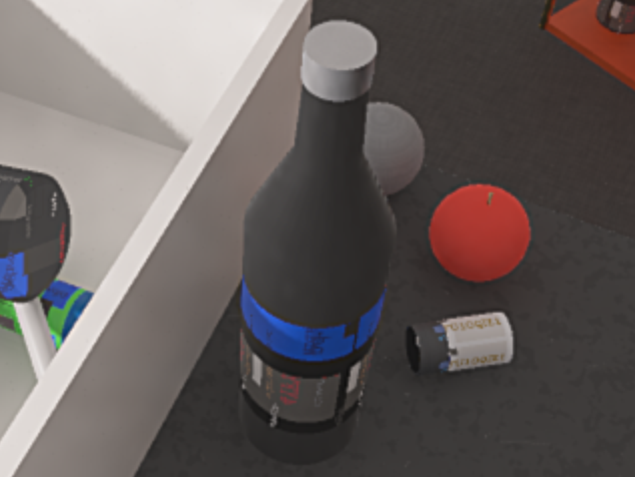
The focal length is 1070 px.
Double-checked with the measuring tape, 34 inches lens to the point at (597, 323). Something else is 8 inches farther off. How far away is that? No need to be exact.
It works out to 42 inches.
